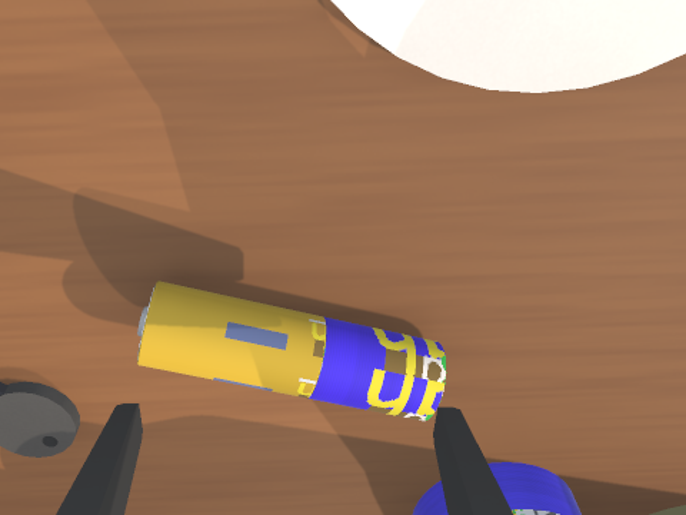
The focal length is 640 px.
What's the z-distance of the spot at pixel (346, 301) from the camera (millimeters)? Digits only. 147
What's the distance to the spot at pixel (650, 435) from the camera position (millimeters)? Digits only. 177
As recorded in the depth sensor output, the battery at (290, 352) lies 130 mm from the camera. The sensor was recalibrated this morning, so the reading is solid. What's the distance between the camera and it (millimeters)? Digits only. 130
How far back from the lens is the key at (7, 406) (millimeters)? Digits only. 149
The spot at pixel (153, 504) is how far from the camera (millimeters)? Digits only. 176
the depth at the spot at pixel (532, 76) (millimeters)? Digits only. 116
